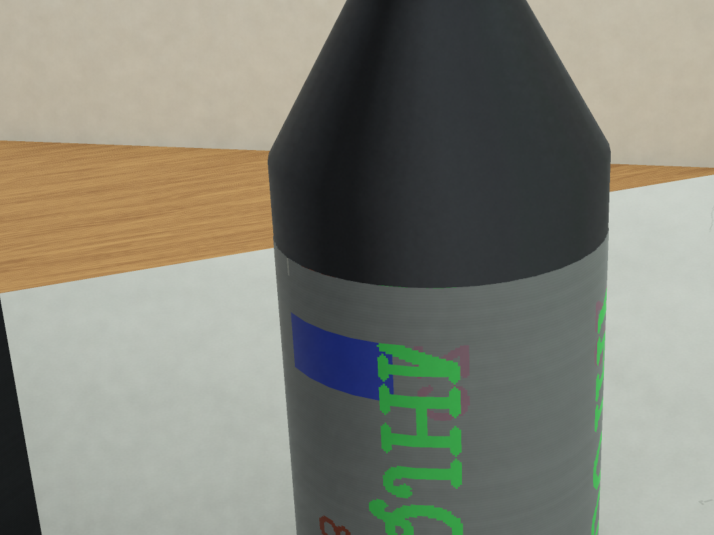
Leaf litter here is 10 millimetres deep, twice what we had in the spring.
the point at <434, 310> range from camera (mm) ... 173
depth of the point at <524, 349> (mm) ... 178
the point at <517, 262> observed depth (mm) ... 172
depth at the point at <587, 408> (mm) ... 192
